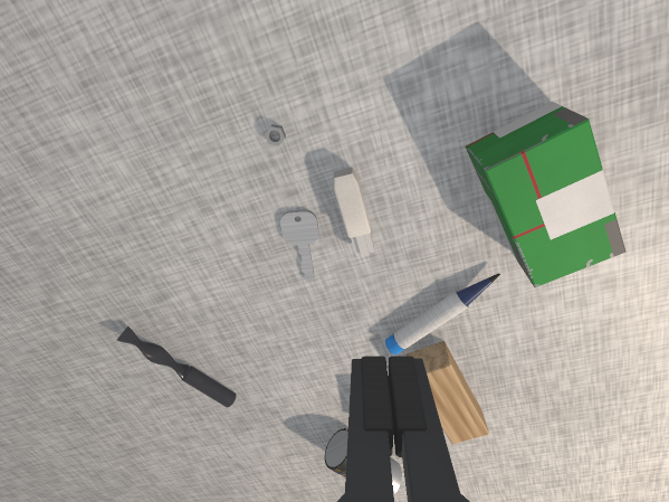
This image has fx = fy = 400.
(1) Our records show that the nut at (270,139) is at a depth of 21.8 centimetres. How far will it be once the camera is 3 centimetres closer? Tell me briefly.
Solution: That comes to 18.8 centimetres.
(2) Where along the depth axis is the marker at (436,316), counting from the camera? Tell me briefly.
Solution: The camera depth at the marker at (436,316) is 26.7 centimetres.
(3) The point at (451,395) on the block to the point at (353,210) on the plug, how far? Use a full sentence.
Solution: The Euclidean distance from the point at (451,395) on the block to the point at (353,210) on the plug measures 15.6 centimetres.
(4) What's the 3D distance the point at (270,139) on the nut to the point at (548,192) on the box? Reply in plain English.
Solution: Straight-line distance, the point at (270,139) on the nut to the point at (548,192) on the box: 14.2 centimetres.
